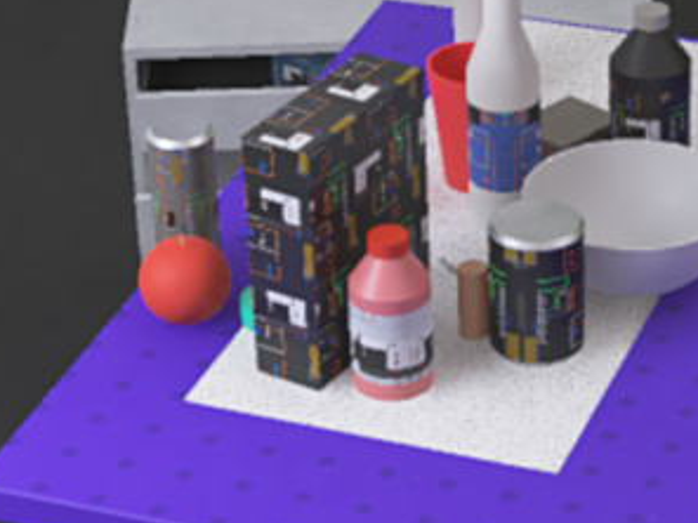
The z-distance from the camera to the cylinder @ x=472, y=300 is 2.14 metres.
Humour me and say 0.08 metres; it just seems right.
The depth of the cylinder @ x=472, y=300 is 2.14 metres.
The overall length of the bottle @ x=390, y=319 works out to 0.14 metres.
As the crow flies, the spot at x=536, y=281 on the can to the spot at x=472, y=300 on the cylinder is 0.08 metres.
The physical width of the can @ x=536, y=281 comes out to 0.07 metres.
